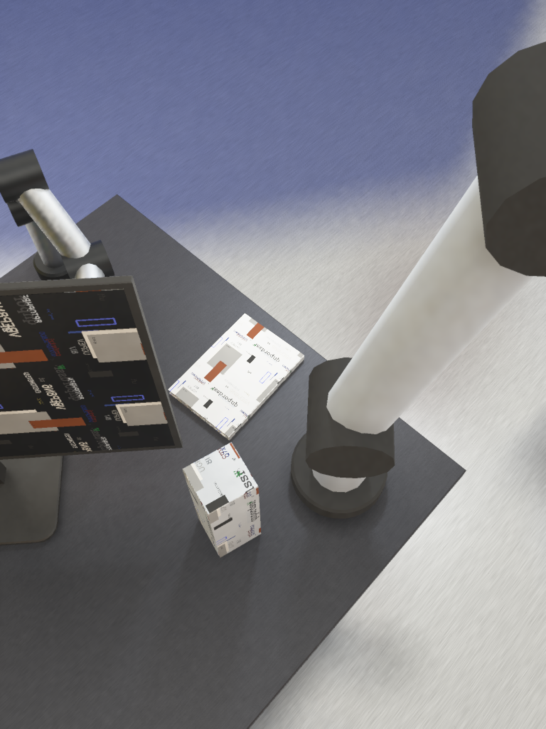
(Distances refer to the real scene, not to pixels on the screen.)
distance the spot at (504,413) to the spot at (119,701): 1.467 m
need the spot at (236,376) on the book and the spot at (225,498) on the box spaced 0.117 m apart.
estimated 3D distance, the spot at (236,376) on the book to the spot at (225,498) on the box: 0.331 m
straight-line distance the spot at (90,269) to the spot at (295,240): 1.359 m
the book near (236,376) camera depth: 1.106 m
